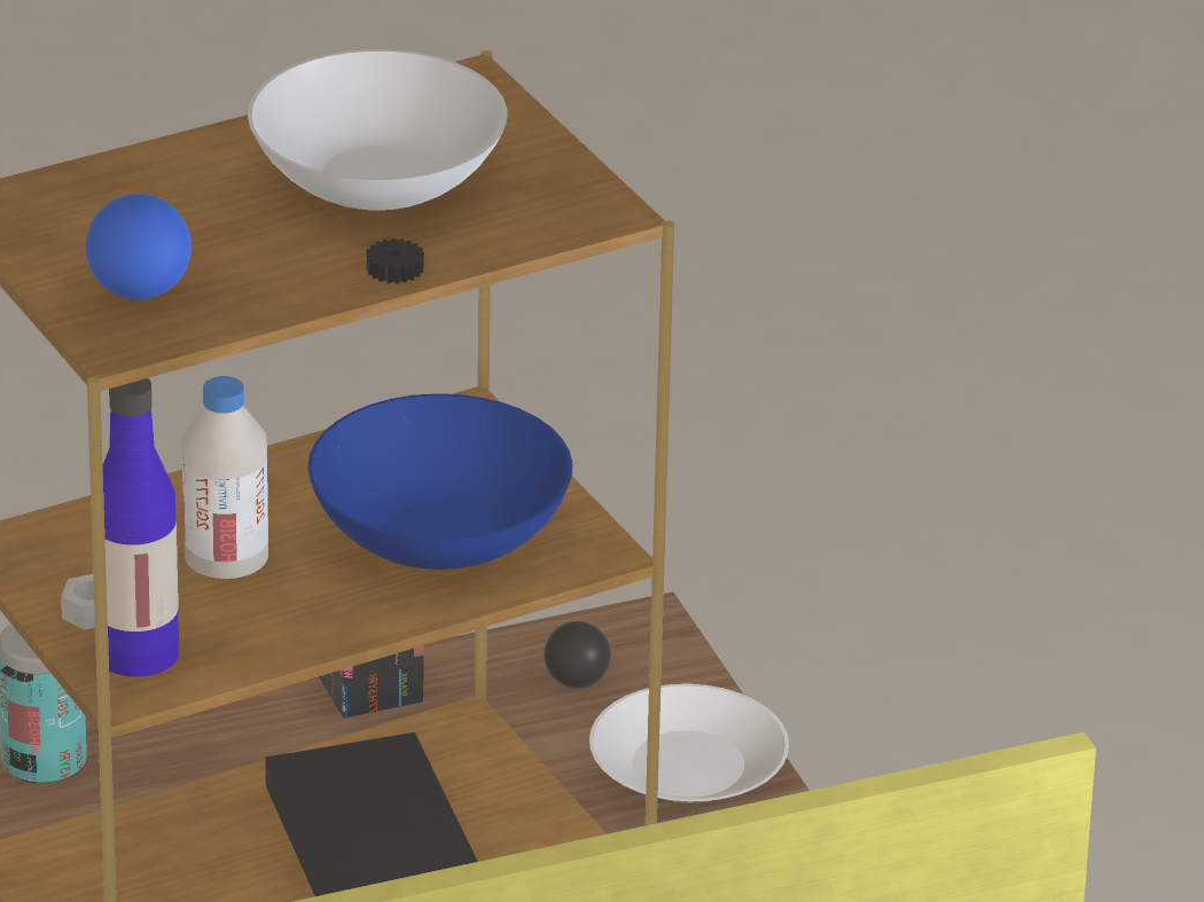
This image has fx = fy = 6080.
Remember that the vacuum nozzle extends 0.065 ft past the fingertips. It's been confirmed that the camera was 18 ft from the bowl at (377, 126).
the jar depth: 19 ft
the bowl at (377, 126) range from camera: 18 ft
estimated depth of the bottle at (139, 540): 18 ft
